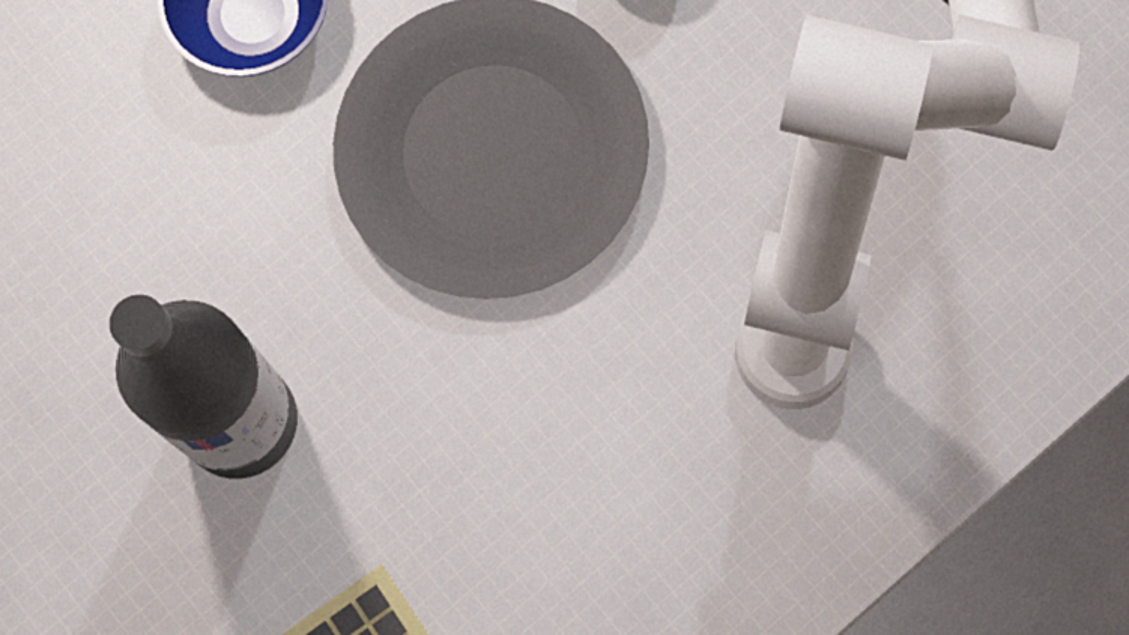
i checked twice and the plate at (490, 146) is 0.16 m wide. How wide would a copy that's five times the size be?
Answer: That would be 0.8 m.
